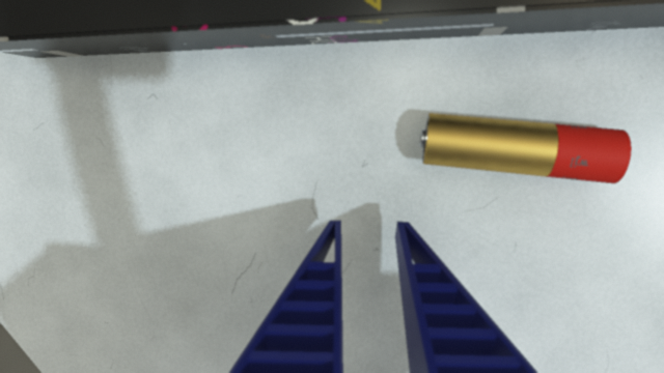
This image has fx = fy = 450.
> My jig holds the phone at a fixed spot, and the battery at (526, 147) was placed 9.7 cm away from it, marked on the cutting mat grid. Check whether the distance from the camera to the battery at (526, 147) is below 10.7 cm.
yes
